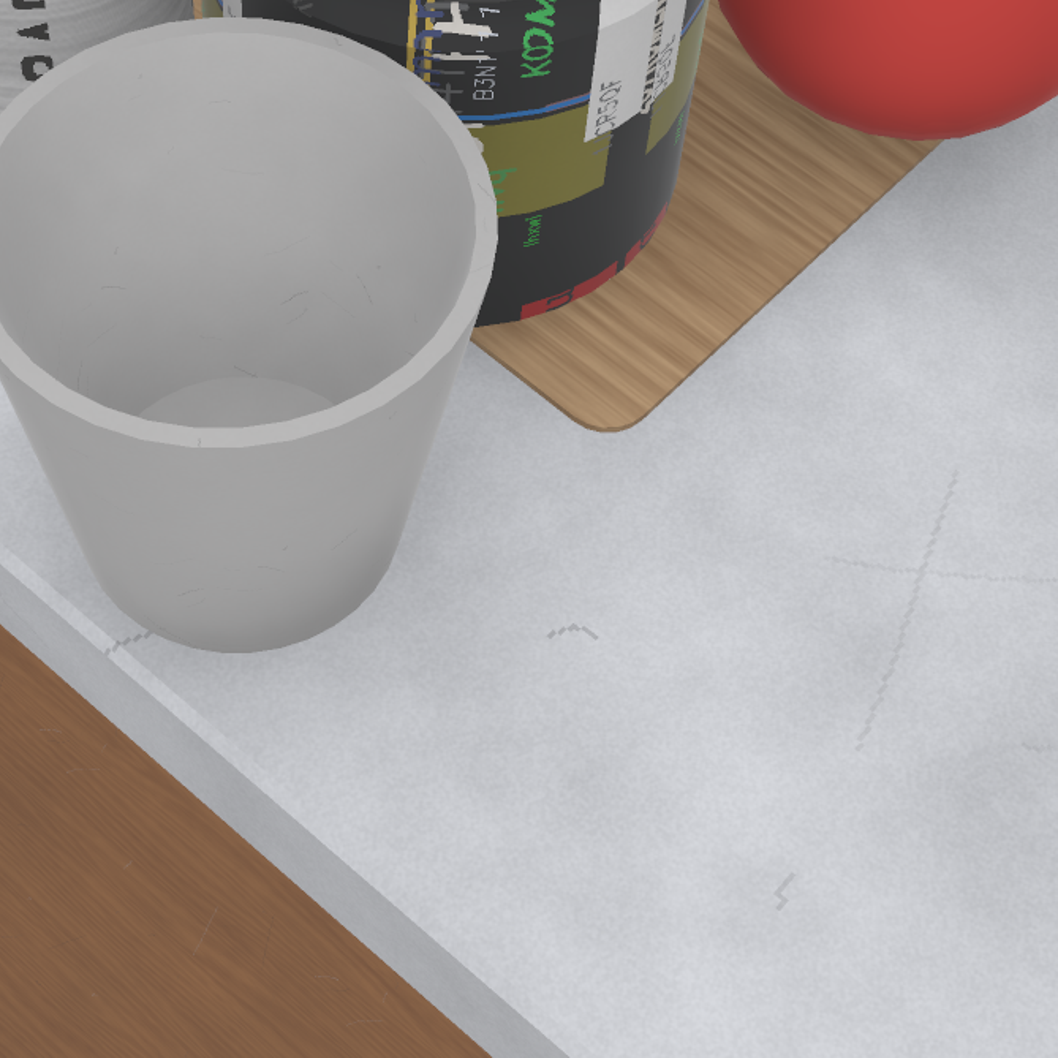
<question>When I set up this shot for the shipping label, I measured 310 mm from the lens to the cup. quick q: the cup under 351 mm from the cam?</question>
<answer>yes</answer>
